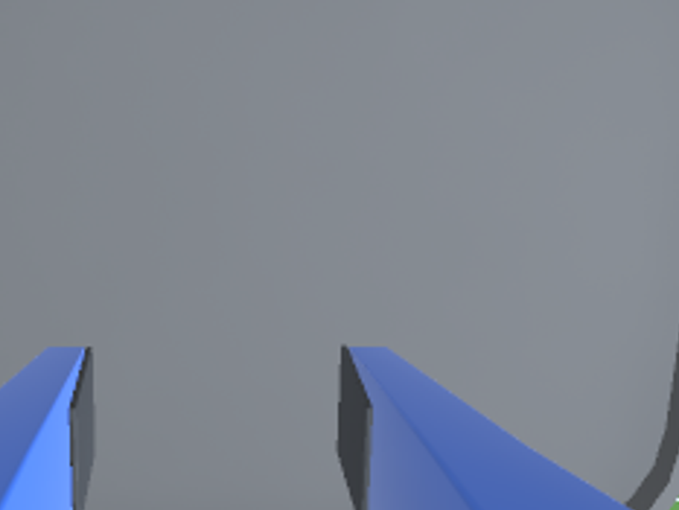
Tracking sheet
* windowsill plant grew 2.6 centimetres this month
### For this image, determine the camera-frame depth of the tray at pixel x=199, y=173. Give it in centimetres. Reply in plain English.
The camera depth at the tray at pixel x=199, y=173 is 21.9 centimetres.

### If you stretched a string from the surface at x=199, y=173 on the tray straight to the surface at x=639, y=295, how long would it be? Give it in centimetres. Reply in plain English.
The surface at x=199, y=173 on the tray and the surface at x=639, y=295 are 10.4 centimetres apart.

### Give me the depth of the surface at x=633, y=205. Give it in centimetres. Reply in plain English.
The surface at x=633, y=205 has a depth from the camera of 23.5 centimetres.

